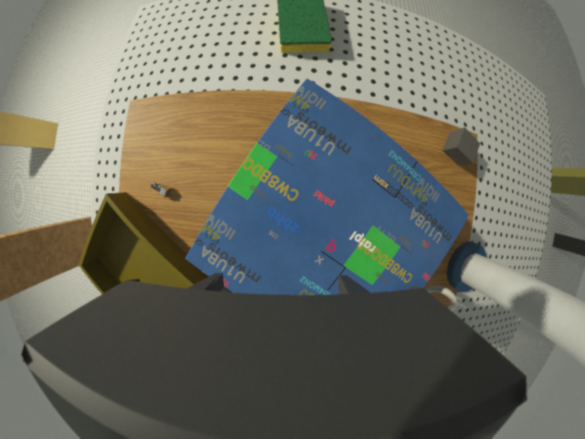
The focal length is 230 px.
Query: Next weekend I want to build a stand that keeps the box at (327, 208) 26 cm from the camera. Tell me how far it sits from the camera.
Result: 21.3 cm
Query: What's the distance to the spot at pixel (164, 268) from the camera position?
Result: 31.7 cm
